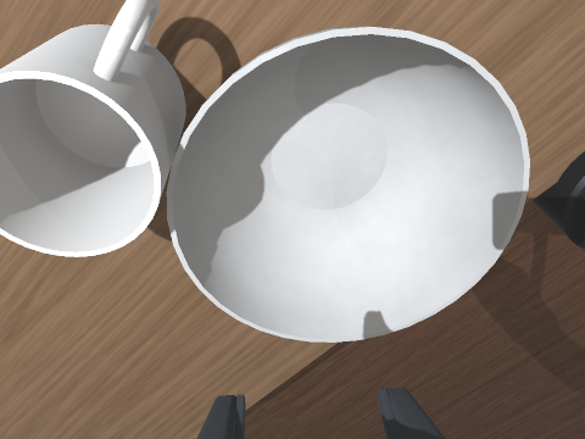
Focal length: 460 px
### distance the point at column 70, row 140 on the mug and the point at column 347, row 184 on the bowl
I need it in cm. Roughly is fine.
18 cm

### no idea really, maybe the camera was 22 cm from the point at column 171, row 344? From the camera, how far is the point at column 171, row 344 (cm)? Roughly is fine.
40 cm

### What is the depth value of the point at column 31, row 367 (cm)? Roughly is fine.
40 cm

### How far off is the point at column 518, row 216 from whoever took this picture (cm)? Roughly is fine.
26 cm

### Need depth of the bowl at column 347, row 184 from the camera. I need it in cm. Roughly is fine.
32 cm

